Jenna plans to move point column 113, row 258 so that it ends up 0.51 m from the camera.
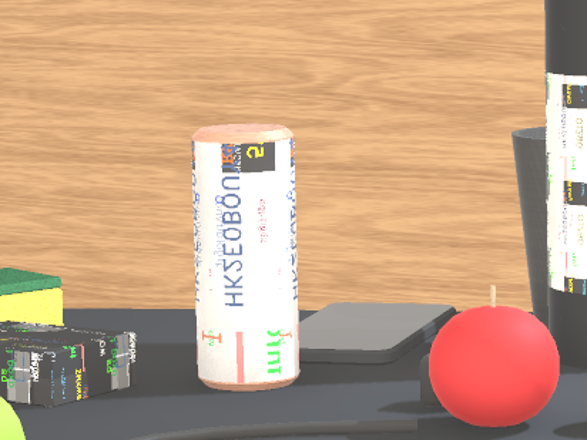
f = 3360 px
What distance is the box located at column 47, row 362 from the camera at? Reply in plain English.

The depth is 1.7 m.

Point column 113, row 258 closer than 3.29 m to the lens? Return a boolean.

false

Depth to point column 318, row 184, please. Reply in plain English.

It's about 5.05 m away.

